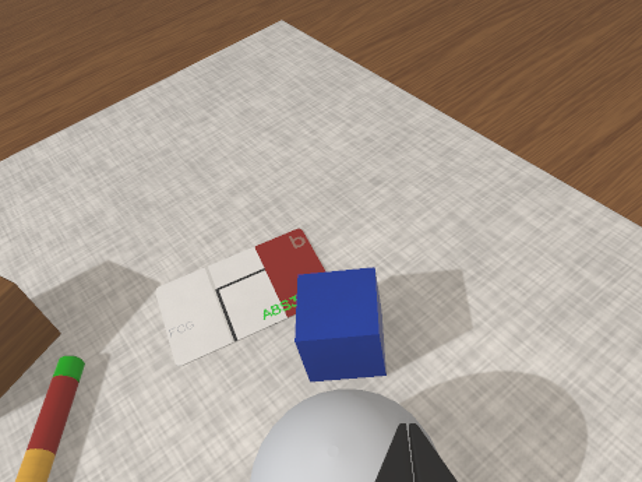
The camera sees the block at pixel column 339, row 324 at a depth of 24 cm.
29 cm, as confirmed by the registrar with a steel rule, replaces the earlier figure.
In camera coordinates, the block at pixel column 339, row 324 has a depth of 29 cm.
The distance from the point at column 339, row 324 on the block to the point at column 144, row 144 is 28 cm.
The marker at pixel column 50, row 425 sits 31 cm from the camera.
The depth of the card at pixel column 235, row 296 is 37 cm.
